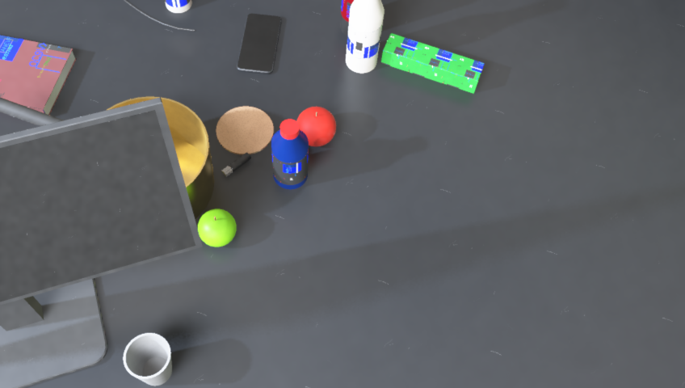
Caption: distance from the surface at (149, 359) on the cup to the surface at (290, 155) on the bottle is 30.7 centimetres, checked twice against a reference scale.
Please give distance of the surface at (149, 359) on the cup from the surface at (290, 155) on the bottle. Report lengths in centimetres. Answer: No need to estimate: it's 30.7 centimetres.
